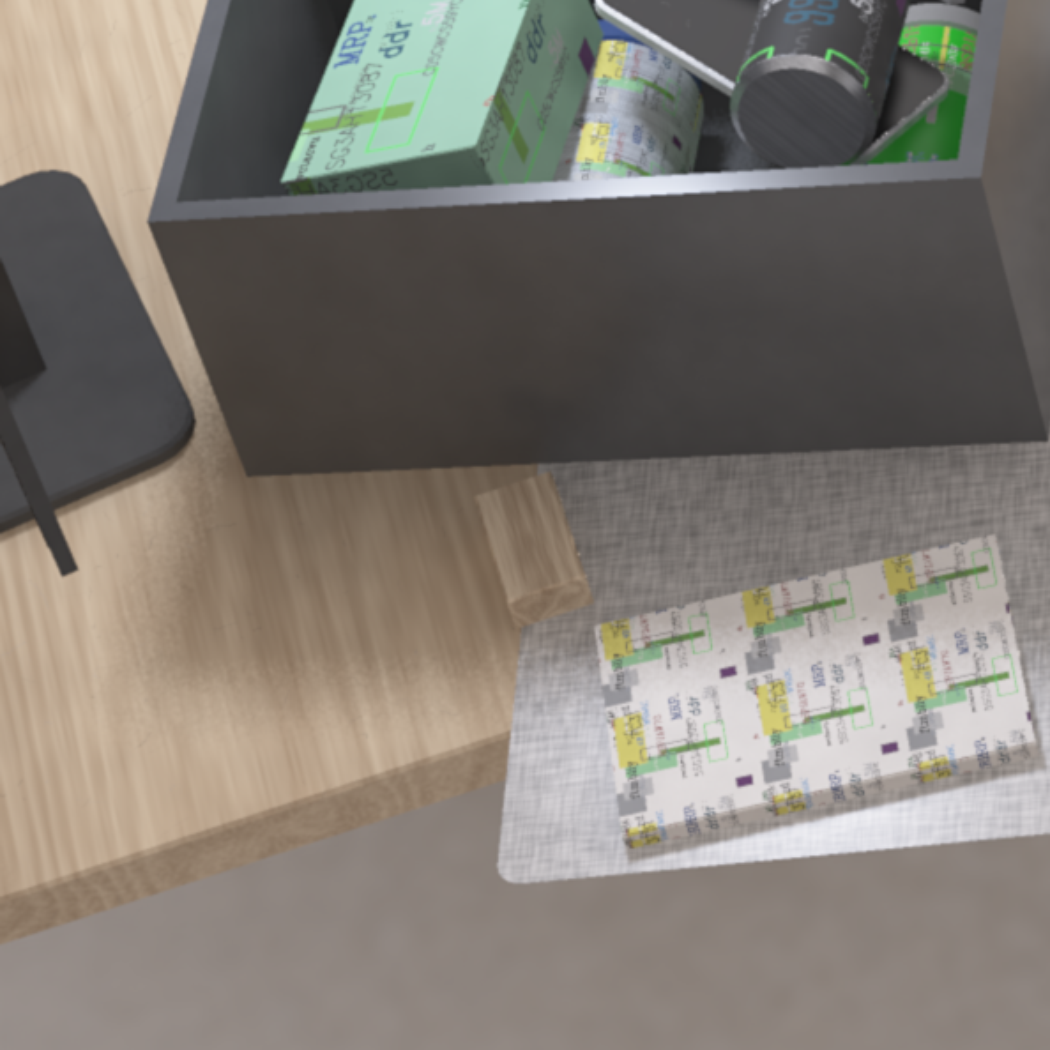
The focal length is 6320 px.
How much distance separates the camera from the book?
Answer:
2.77 meters
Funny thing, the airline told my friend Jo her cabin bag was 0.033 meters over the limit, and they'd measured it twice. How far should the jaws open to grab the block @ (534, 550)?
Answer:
0.04 meters
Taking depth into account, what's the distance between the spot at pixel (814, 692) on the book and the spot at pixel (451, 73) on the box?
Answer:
0.34 meters
